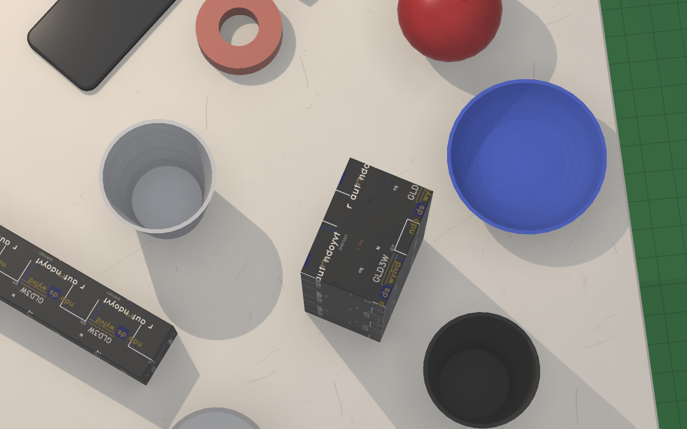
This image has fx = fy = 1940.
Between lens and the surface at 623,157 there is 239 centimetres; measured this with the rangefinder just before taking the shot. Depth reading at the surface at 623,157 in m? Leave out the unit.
2.39

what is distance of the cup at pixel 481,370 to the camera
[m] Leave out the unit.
1.49

